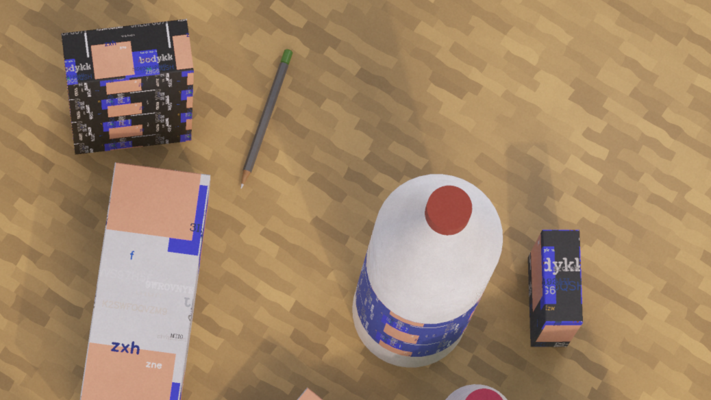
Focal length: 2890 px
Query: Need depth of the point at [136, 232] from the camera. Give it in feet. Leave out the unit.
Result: 7
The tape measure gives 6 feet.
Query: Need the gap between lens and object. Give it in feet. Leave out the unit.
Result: 6
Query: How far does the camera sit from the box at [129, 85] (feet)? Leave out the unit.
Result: 6
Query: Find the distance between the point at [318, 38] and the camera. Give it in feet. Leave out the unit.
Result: 6
